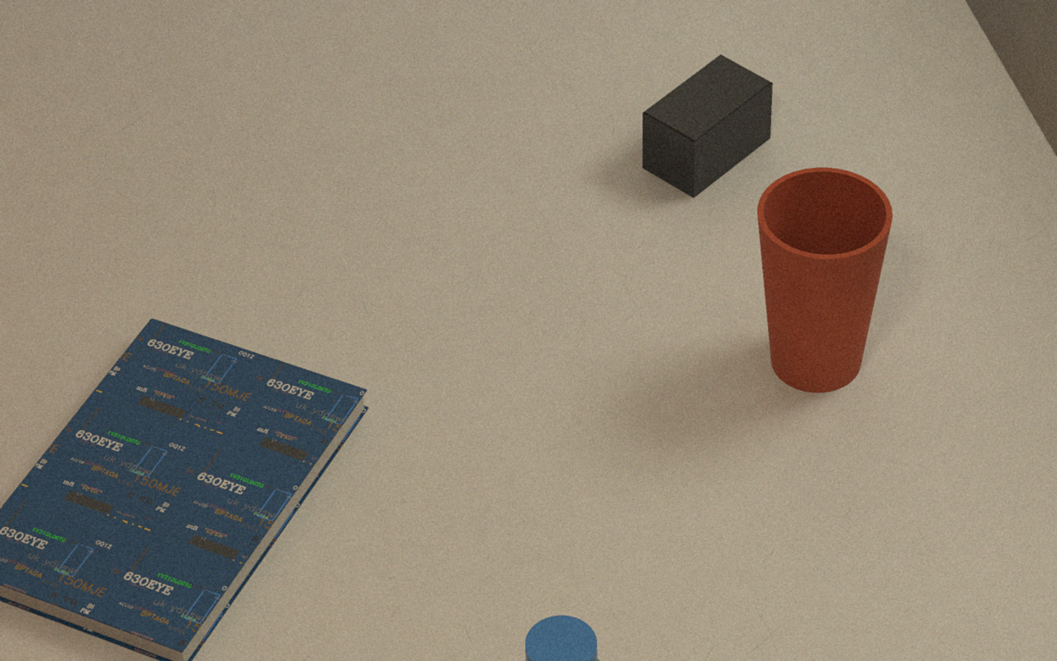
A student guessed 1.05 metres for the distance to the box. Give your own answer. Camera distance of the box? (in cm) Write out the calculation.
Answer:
Physical span ≈ 8.0 cm
Opposite edges: (648, 170), (765, 79)
Apparent span = √((765 − 648)² + (170 − 79)²) = 148 px
Focal length ≈ 2960 px
Distance = focal length × physical span ÷ apparent span = 2960 × 8.0 ÷ 148 = 160.0 cm
